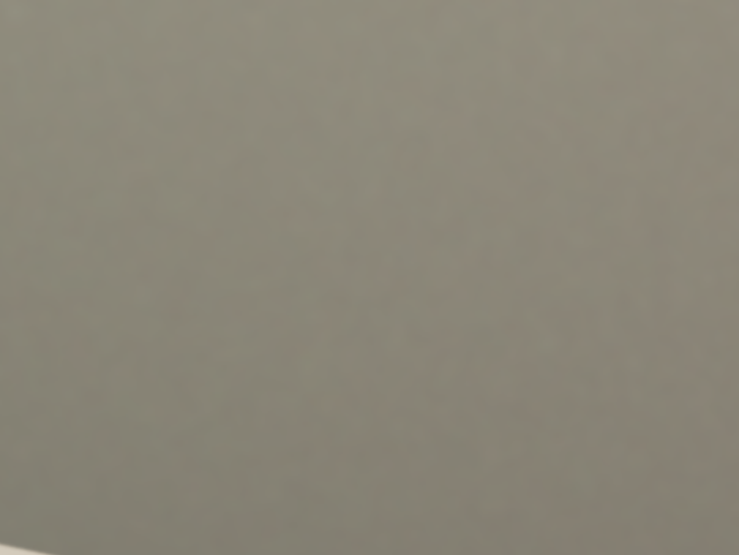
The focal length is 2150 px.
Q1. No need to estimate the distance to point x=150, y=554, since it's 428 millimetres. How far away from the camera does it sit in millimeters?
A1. 428 millimetres.

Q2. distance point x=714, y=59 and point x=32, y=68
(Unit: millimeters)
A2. 126 millimetres.

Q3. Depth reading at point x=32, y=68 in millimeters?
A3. 399 millimetres.

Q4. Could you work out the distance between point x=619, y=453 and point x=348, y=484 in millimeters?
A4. 53 millimetres.

